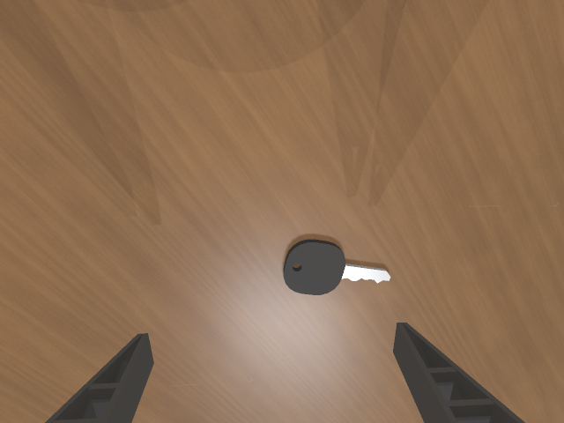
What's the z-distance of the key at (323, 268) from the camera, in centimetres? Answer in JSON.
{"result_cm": 15}

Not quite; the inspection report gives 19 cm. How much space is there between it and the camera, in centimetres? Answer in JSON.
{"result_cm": 19}

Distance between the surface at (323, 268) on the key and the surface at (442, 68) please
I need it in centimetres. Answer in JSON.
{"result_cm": 11}

